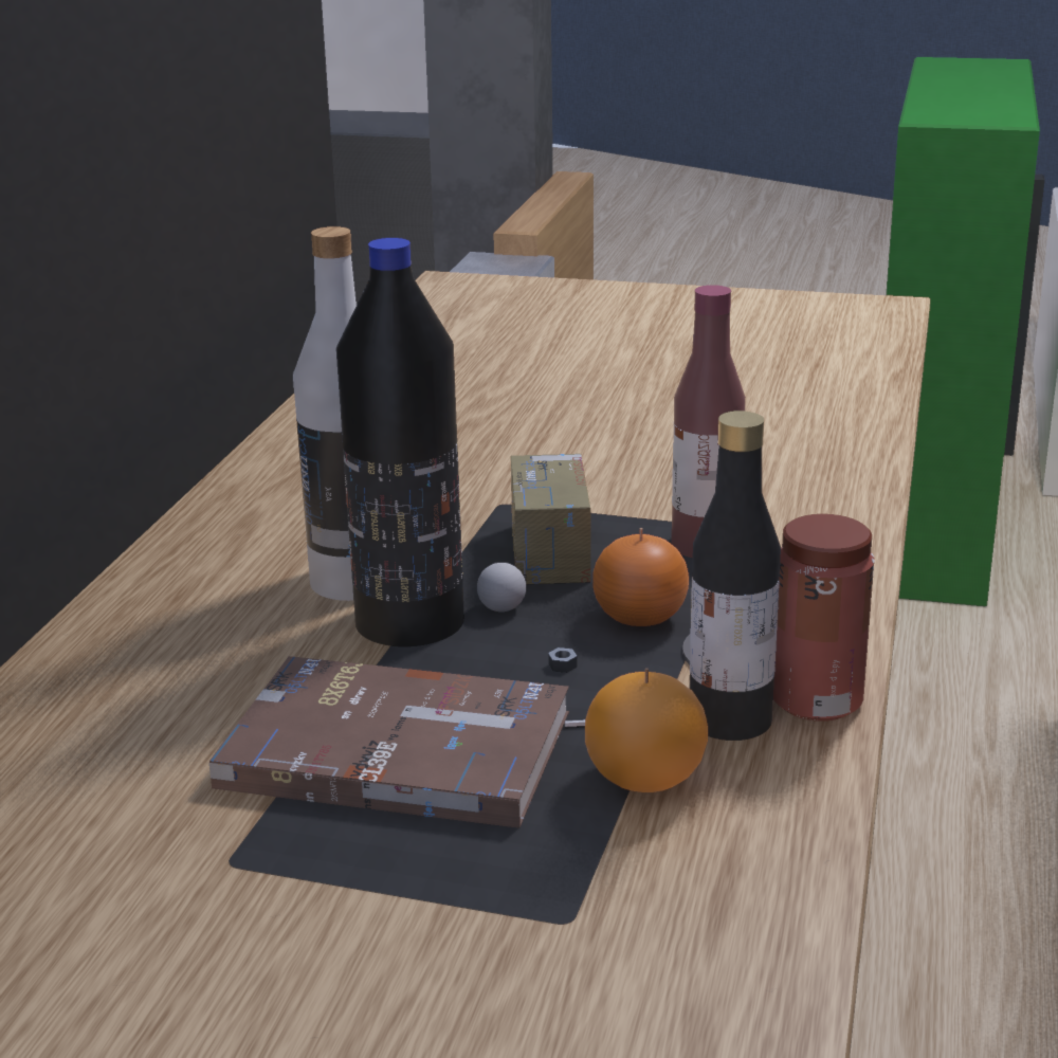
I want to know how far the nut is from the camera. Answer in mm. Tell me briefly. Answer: Approximately 1262 mm.
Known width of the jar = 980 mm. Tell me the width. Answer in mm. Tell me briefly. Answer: It looks closer to 63 mm, so I'd double-check that 980 mm.
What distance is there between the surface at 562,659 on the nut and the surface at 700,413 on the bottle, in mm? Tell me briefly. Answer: Straight line: 257 mm.
